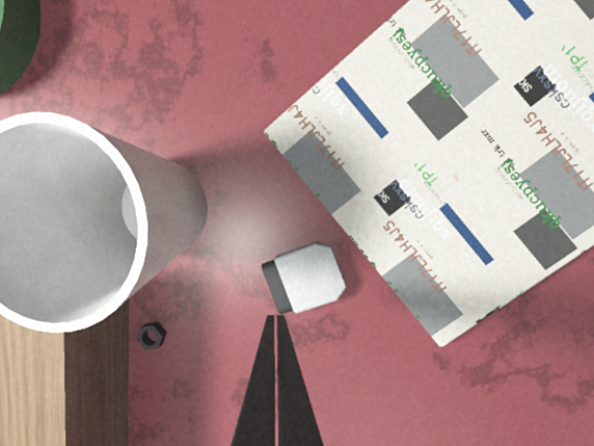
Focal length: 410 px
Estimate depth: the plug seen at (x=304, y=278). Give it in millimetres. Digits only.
197
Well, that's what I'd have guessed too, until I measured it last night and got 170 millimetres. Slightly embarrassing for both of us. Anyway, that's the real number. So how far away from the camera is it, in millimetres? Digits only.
170
